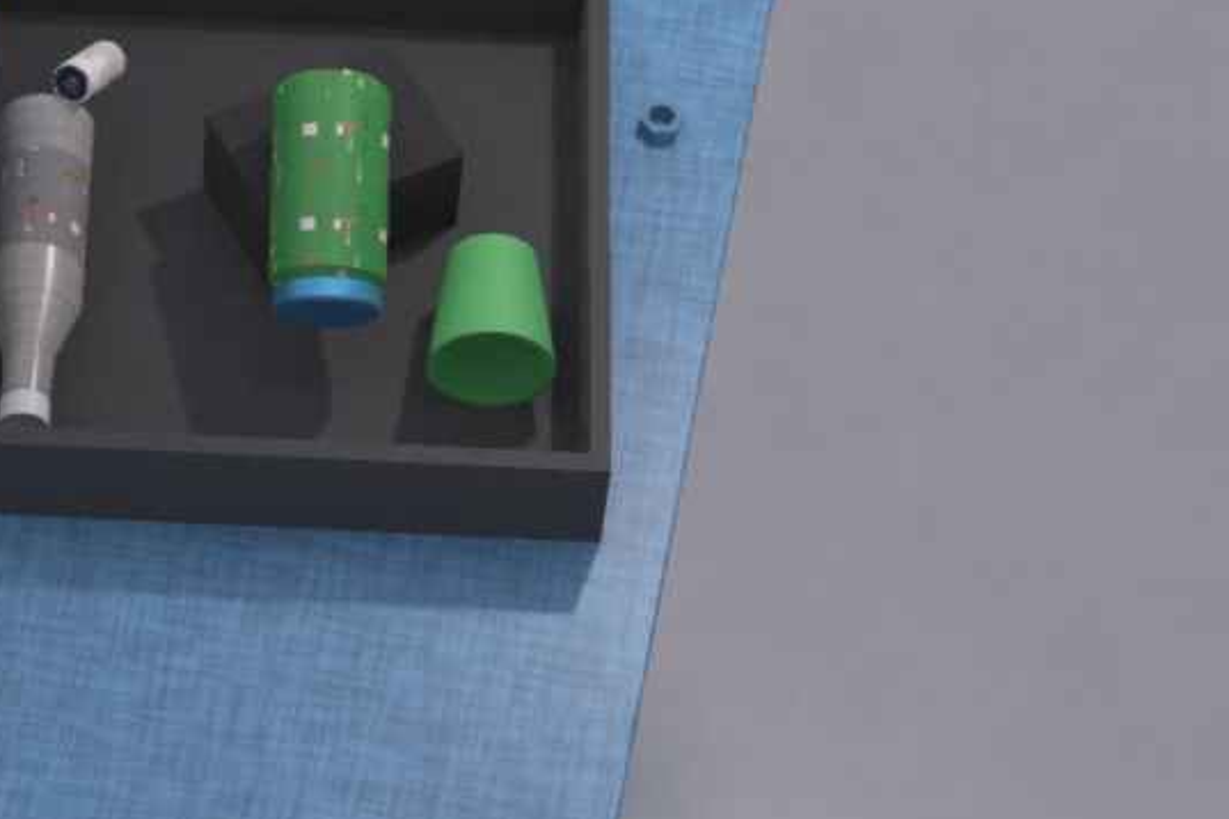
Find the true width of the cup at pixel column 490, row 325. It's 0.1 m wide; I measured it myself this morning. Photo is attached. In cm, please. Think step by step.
True size ≈ 10.0 cm, as given
So the width is 10.0 cm.
